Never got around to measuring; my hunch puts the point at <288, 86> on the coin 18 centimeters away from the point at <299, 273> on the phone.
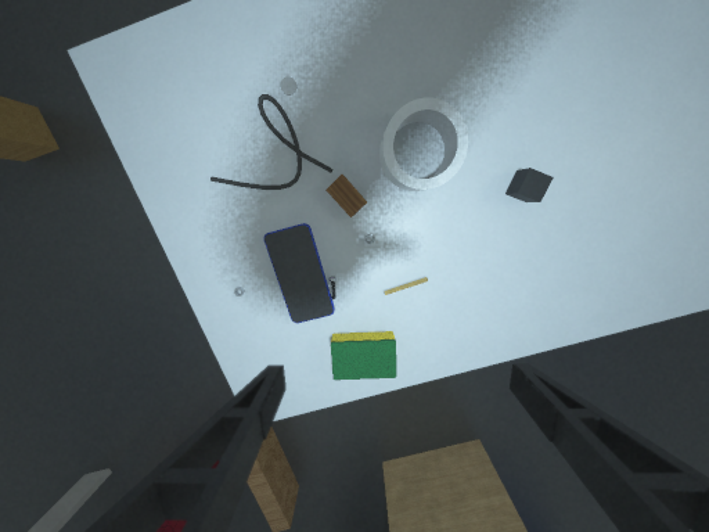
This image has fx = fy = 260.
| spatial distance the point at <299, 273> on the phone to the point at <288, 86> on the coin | 25 centimeters |
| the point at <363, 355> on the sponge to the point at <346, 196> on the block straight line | 23 centimeters |
